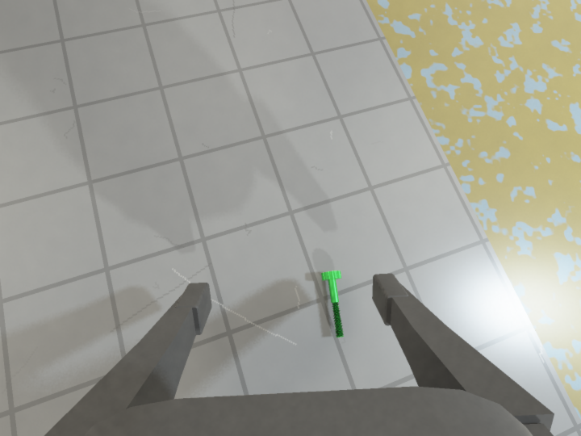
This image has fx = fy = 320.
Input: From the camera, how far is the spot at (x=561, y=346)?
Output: 16.3 cm.
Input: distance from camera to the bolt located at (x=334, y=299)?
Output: 15.2 cm.
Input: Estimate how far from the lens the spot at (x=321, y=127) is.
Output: 18.6 cm.
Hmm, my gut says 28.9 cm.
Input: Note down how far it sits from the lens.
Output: 18.6 cm.
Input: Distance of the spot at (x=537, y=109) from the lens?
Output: 20.5 cm.
